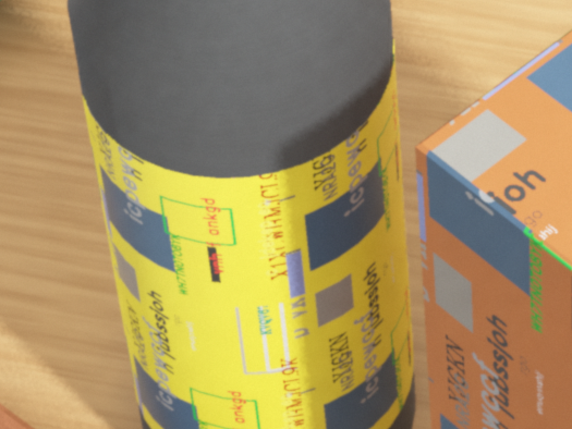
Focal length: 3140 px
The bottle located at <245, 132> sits 22.7 inches from the camera.
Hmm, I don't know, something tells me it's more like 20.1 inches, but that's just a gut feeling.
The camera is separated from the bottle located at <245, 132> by 22.7 inches.
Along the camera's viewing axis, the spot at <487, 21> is 30.1 inches out.
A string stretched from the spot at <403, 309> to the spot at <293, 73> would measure 3.9 inches.
